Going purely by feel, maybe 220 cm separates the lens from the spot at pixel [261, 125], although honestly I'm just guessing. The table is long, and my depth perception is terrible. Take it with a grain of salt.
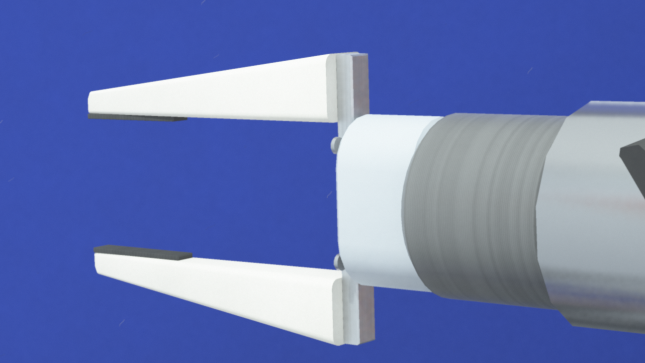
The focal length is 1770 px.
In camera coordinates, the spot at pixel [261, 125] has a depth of 160 cm.
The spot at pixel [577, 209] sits 44 cm from the camera.
